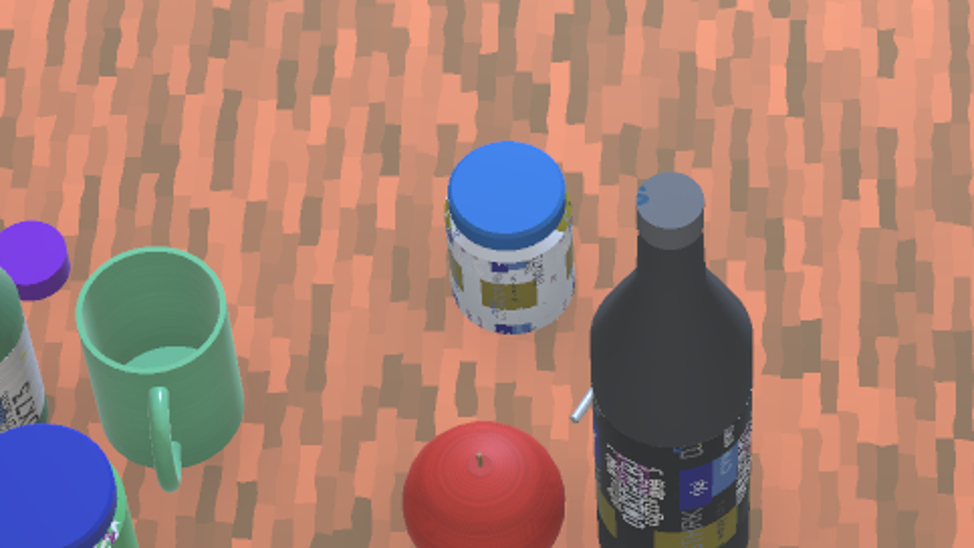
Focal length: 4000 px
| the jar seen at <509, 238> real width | 0.06 m |
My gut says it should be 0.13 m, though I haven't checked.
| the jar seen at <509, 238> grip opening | 0.06 m |
